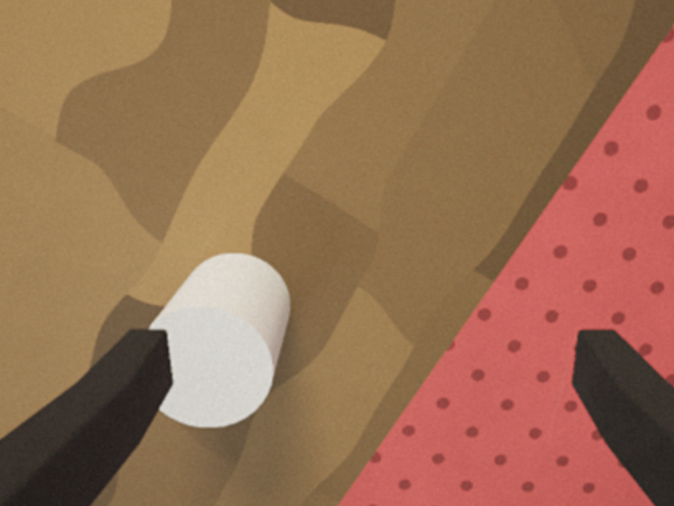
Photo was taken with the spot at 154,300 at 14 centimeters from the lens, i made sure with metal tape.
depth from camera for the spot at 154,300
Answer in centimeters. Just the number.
14
